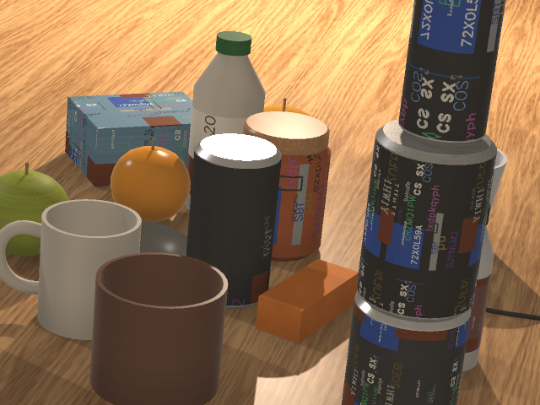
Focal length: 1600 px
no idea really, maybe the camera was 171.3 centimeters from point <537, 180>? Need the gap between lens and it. approximately 155.5 centimeters
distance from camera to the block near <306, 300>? approximately 119 centimeters
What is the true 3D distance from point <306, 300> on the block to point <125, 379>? approximately 18.2 centimeters
